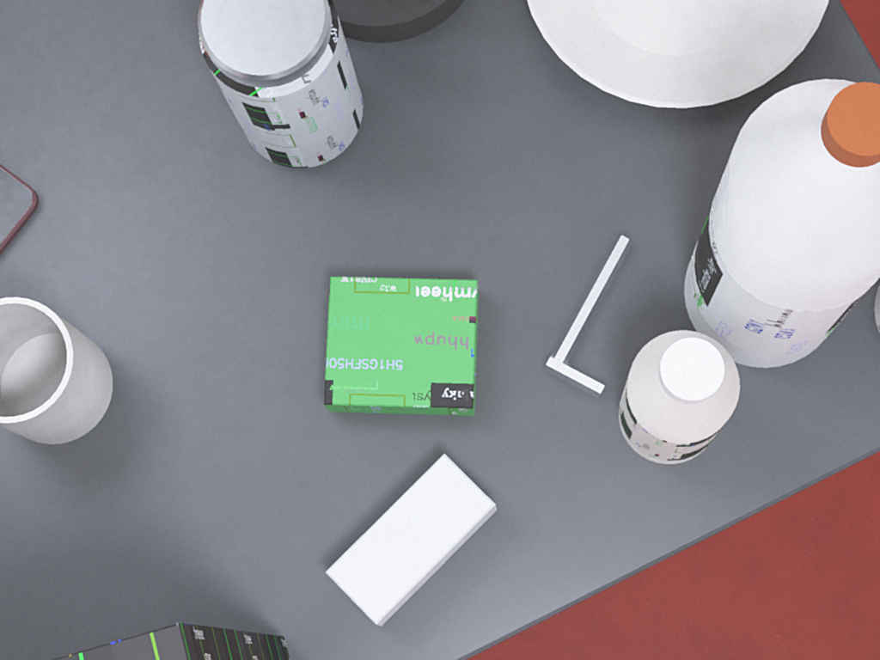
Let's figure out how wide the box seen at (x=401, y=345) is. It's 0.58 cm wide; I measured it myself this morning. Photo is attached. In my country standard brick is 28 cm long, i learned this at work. About 8.3 cm, going by the photo. Is 0.58 cm a typo?
